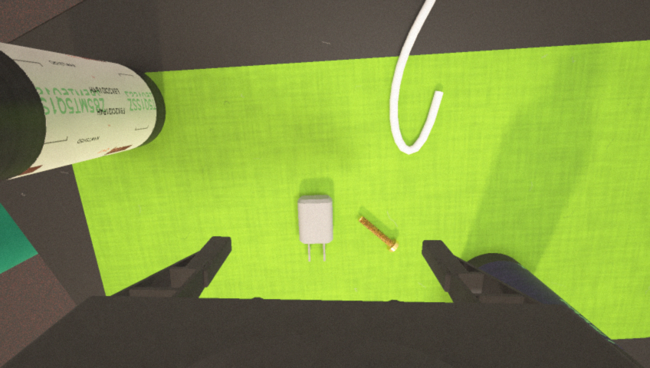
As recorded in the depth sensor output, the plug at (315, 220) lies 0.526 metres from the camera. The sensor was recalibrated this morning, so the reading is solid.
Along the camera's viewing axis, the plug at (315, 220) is 0.526 metres out.
